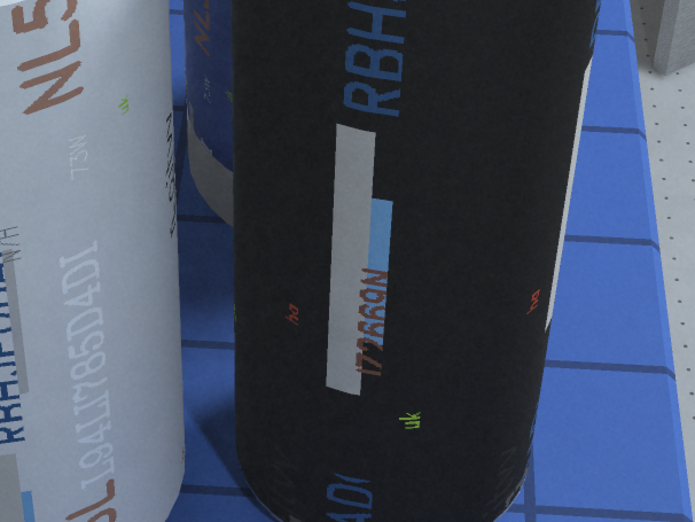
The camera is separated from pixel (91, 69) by 242 millimetres.
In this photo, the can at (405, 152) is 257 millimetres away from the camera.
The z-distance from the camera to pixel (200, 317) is 365 millimetres.
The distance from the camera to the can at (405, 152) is 257 millimetres.
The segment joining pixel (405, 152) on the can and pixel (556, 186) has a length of 30 millimetres.
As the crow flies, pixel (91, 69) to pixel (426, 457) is 94 millimetres.
